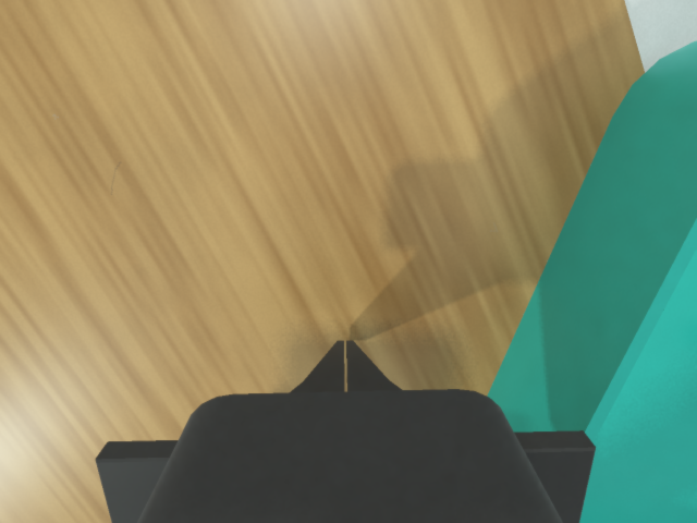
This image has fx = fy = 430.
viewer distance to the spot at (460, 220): 15 centimeters
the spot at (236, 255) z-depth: 15 centimeters
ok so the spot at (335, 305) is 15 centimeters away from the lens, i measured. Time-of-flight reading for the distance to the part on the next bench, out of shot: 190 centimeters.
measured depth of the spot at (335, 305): 15 centimeters
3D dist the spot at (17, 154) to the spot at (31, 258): 3 centimeters
